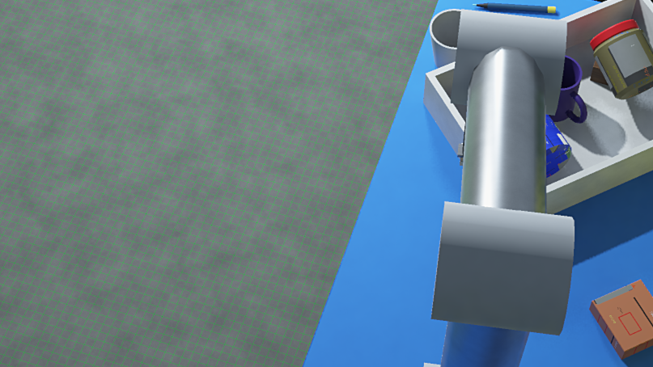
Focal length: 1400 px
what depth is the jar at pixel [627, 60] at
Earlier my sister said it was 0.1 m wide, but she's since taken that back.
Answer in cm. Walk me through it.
Actual size ≈ 8.0 cm
Endpoints: (602, 71), (651, 47)
Size in pixels = √((651 − 602)² + (71 − 47)²) = 55 px
Distance = focal length × actual size / size in pixels = 1400 × 8.0 / 55 = 203.6 cm
